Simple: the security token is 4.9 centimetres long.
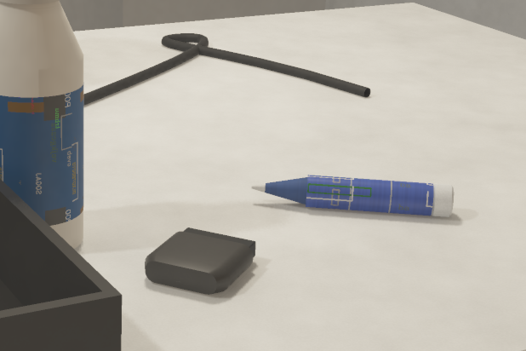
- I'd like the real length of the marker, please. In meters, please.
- 0.1 m.
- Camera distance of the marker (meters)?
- 0.601 m.
